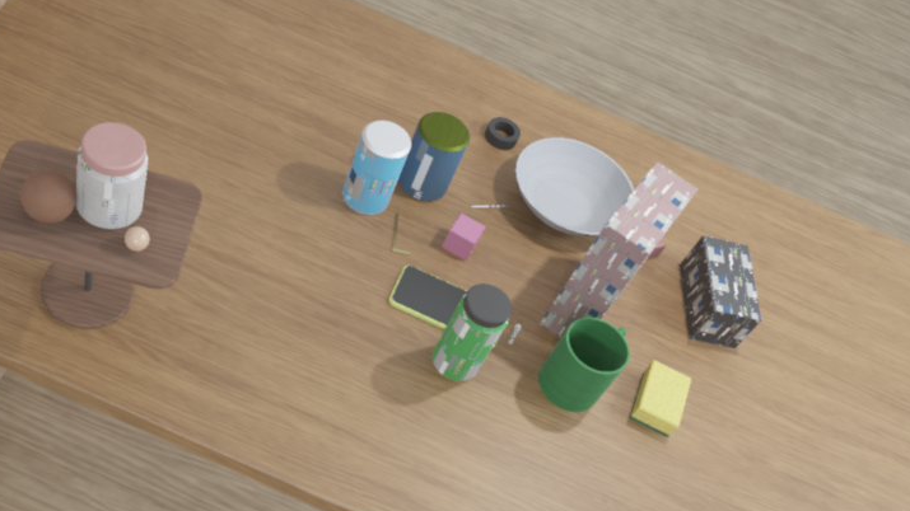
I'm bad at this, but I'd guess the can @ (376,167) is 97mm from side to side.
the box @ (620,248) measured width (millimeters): 61
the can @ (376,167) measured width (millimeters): 64
